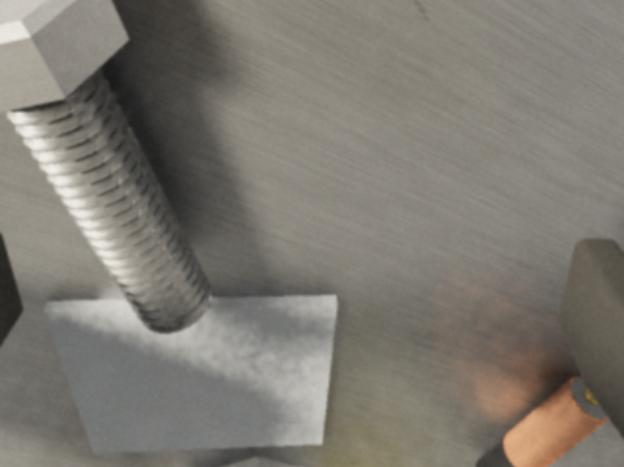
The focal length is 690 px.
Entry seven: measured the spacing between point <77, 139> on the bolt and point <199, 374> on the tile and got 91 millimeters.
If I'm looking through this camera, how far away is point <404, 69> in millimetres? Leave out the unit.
121
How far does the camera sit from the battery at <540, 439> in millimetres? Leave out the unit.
201
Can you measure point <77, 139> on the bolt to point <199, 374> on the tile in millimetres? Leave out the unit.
91
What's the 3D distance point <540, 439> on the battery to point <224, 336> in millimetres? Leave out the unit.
99
